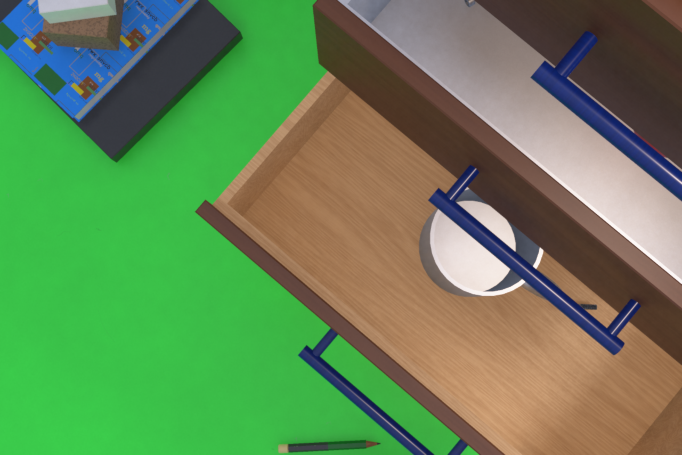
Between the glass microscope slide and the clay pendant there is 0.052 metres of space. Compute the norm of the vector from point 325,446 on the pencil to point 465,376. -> 0.204 metres
